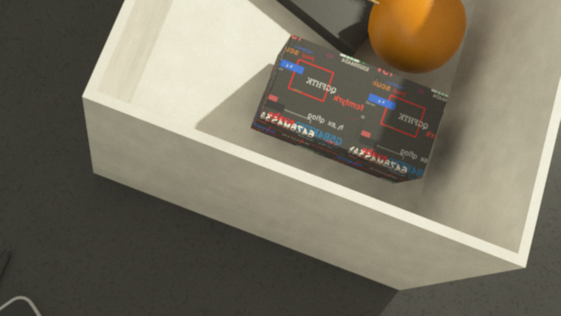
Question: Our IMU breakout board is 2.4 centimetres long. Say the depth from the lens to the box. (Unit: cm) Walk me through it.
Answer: Actual size: about 13.1 cm
Edges: (268, 80), (433, 144)
Apparent size = sqrt((433 - 268)^2 + (144 - 80)^2) = 177 px
Focal length: about 850 px
Depth = focal length * actual size / apparent size = 850 * 13.1 / 177 = 62.9 cm
